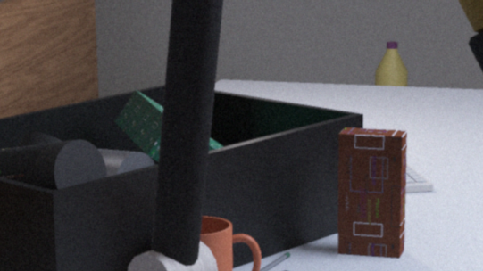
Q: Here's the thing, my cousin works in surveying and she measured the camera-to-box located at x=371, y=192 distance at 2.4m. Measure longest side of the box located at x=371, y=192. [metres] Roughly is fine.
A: 0.2m
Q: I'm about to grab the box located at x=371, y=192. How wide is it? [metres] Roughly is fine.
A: 0.1m
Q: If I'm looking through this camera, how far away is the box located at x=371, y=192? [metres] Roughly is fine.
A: 2.4m
